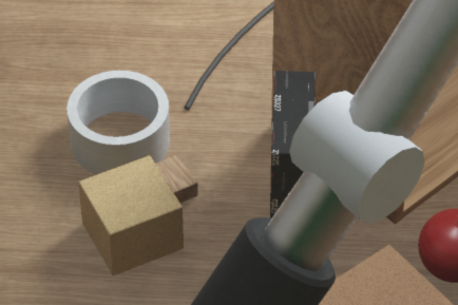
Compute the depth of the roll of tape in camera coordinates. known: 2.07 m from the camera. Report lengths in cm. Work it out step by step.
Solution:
Depth = 207.0 cm (given)
No estimate is needed, so the answer is 207.0 cm.
